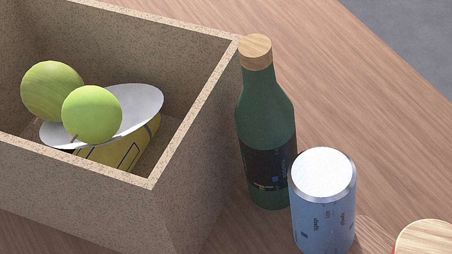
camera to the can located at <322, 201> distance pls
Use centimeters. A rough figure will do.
About 63 cm.
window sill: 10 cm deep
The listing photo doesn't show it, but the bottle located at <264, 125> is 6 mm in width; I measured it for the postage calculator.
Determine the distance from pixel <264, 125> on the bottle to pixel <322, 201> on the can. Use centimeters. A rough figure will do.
About 9 cm.
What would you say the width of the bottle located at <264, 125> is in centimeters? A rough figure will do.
Roughly 6 cm. The 6 mm figure must have the wrong number or unit.
